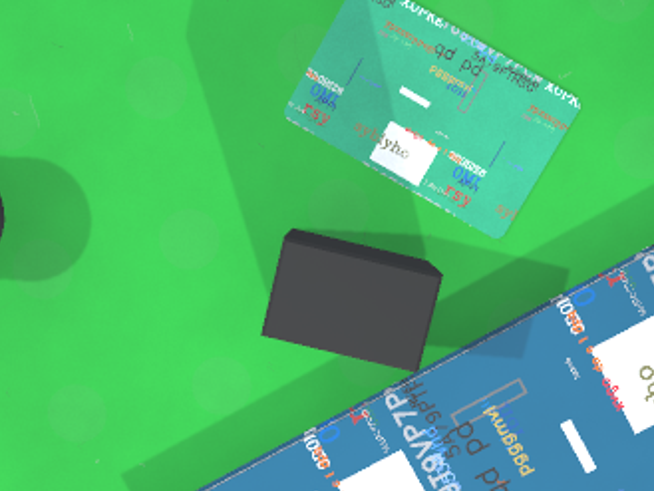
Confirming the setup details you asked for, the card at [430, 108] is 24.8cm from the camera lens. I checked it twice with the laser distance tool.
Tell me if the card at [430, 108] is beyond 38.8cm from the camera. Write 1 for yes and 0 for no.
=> 0
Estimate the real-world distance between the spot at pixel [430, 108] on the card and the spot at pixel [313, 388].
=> Straight line: 9.2cm.
